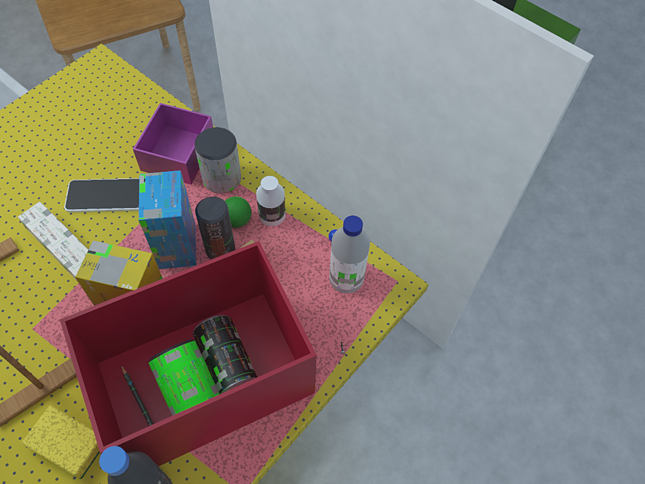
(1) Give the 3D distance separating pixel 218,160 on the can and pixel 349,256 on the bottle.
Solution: 302 millimeters.
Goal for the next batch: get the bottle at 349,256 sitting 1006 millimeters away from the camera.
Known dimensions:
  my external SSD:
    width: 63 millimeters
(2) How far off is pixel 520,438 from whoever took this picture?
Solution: 1898 millimeters.
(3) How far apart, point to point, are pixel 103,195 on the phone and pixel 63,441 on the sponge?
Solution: 455 millimeters.
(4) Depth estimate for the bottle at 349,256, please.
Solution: 1001 millimeters.
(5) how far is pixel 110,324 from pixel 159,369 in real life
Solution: 105 millimeters.
